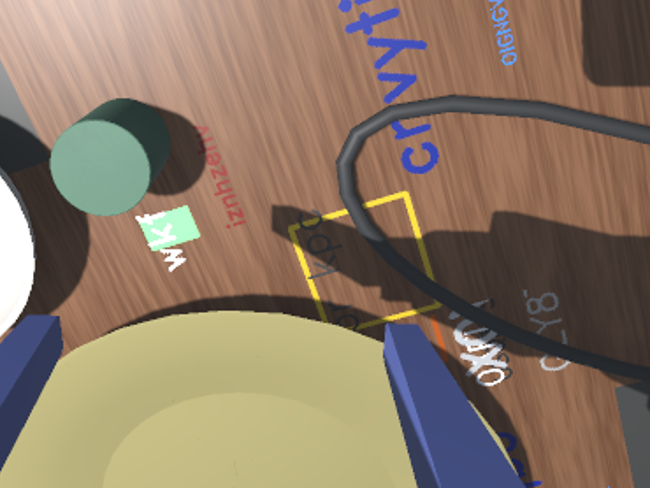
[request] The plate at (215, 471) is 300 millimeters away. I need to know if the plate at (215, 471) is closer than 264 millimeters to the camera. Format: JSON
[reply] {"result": false}
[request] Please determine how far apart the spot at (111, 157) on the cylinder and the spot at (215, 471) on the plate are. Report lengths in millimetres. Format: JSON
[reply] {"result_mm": 179}
